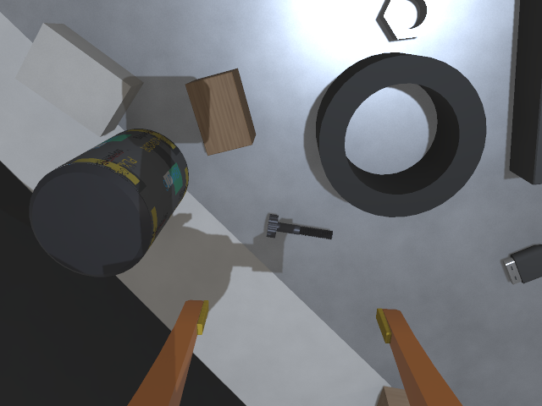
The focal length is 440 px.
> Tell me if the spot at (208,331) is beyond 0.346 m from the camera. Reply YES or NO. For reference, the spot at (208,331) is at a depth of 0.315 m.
NO.
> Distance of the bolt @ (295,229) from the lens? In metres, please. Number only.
0.272
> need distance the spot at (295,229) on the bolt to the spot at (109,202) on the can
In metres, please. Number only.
0.118
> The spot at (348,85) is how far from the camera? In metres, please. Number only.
0.215
